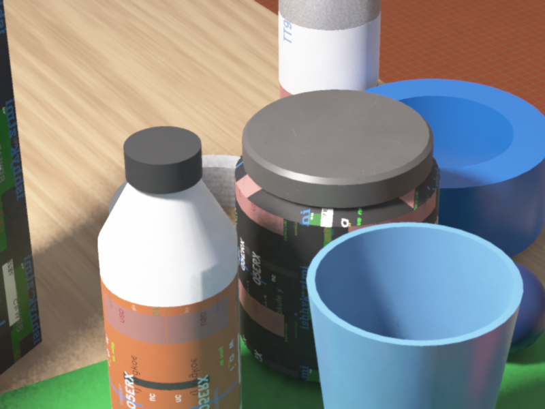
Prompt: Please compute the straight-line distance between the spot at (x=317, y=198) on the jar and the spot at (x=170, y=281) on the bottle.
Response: 0.078 metres.

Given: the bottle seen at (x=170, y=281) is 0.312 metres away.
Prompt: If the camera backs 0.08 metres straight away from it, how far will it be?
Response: 0.392 metres.

